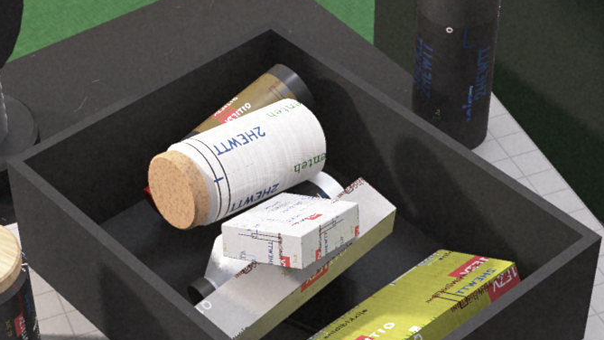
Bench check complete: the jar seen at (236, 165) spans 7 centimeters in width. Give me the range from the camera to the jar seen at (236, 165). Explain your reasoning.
True span ≈ 7.0 cm (your figure)
Edge pixels: (221, 125), (253, 202)
Span in the image = √((253 - 221)² + (202 - 125)²) = 83 px
Focal length ≈ 1520 px
Depth = focal length · true span / span in the image = 1520 · 7.0 / 83 = 128.2 cm
